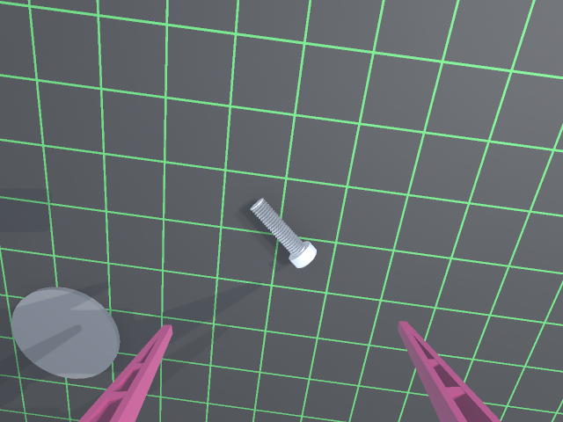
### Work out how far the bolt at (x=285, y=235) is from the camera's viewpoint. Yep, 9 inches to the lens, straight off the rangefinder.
9 inches

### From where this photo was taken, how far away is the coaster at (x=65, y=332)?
11 inches

